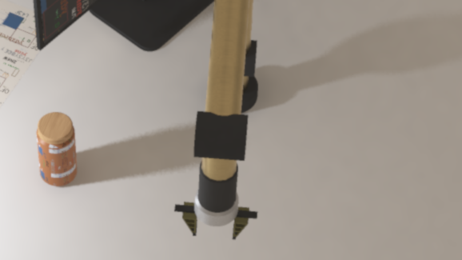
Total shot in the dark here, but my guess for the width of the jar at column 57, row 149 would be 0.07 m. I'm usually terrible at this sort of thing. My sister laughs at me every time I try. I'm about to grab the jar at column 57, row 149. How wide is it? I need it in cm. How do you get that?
Depth ≈ 326.6 cm
Endpoints: (37, 150), (75, 147)
Size in pixels = sqrt((75 - 37)^2 + (150 - 147)^2) = 38 px
Focal length ≈ 1940 px
Real size = depth * size in pixels / focal length = 326.6 * 38 / 1940 = 6.4 cm
